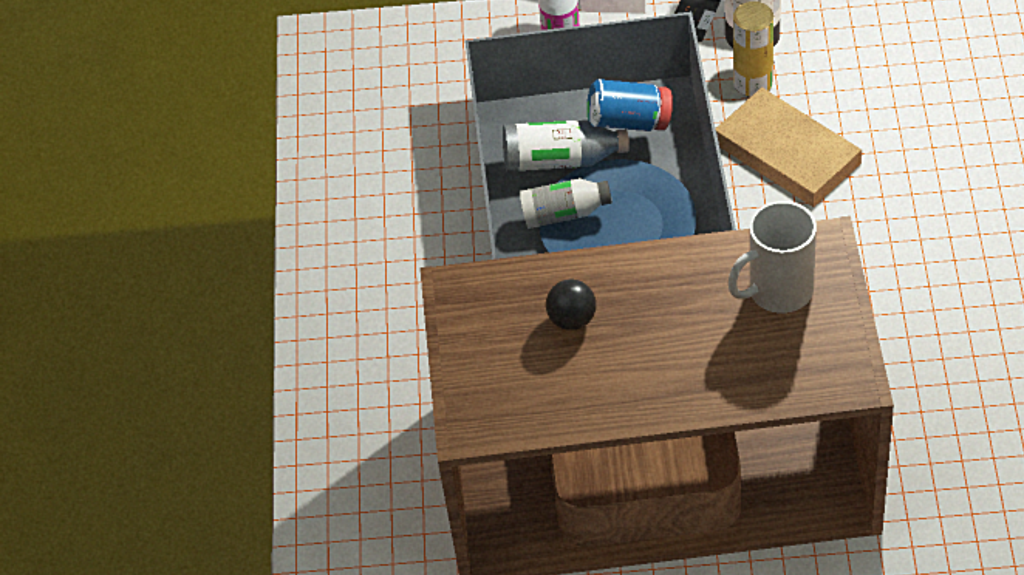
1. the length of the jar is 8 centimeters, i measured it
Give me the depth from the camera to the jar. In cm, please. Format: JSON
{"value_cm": 228}
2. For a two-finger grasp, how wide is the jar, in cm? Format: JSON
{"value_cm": 4}
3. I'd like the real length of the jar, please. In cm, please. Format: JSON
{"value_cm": 8}
